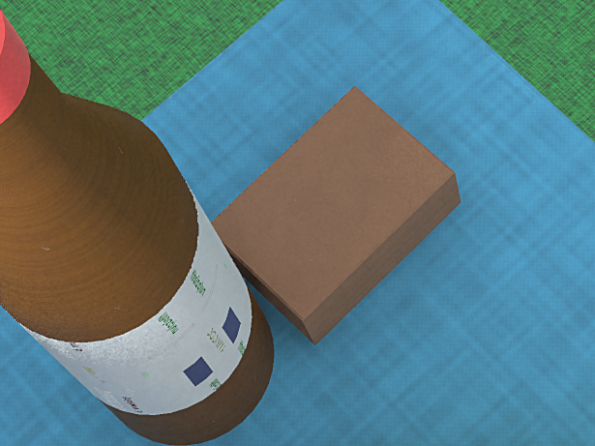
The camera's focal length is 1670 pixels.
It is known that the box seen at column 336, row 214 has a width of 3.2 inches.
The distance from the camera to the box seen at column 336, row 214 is 24.1 inches.
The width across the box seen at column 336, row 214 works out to 3.2 inches.
